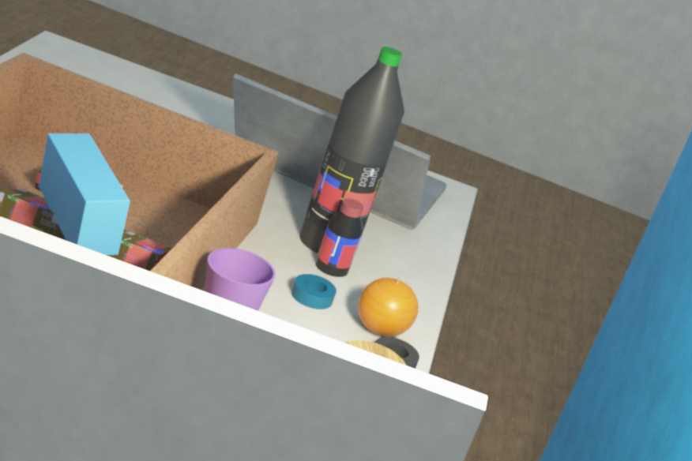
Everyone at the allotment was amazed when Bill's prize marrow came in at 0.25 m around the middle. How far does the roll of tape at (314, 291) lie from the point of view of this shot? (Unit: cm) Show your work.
Actual span ≈ 5.7 cm
Edges: (293, 284), (333, 298)
Span in pixels = √((333 − 293)² + (298 − 284)²) = 42 px
Focal length ≈ 1200 px
Distance = focal length × actual span ÷ span in pixels = 1200 × 5.7 ÷ 42 = 162.9 cm
